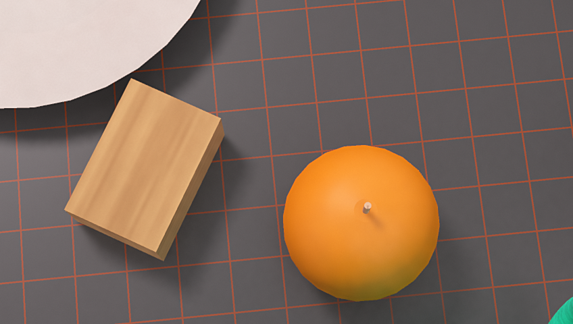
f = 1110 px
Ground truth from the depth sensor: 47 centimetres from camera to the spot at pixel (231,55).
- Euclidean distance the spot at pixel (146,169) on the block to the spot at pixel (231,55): 7 centimetres
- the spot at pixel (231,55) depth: 47 centimetres
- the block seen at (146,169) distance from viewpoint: 43.1 centimetres
